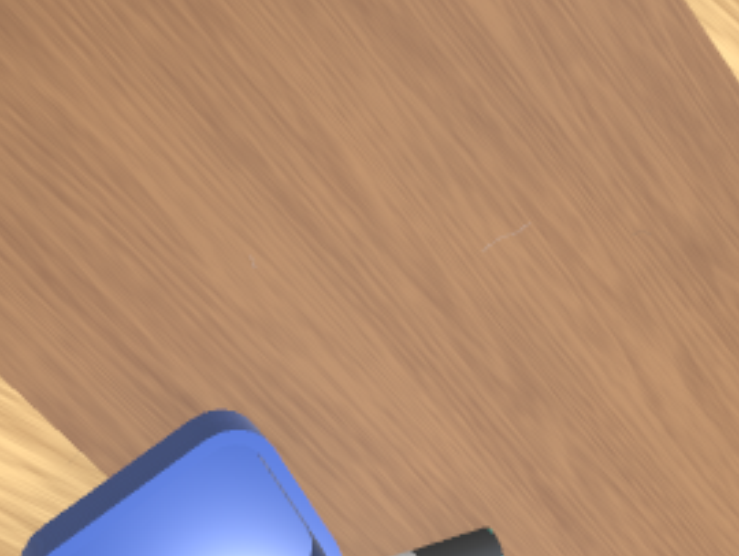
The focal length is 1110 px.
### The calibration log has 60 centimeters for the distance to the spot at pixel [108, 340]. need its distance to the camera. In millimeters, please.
600mm

